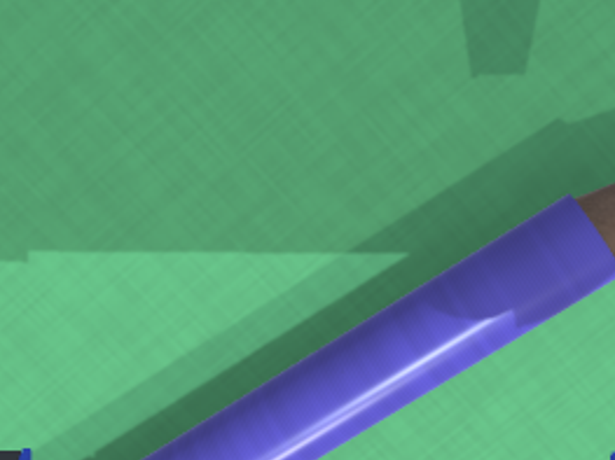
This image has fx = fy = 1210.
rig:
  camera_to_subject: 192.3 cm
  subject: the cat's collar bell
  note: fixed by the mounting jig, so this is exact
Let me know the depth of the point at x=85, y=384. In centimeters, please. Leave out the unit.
20.3
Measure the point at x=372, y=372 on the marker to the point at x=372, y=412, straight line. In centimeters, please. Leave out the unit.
0.7
